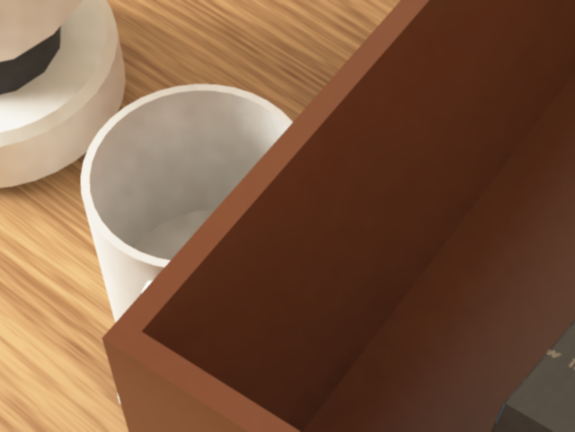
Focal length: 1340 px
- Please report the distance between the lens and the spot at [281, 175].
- 36 centimetres
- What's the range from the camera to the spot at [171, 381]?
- 33 centimetres
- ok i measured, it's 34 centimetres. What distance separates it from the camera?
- 34 centimetres
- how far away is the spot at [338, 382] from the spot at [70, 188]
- 15 centimetres
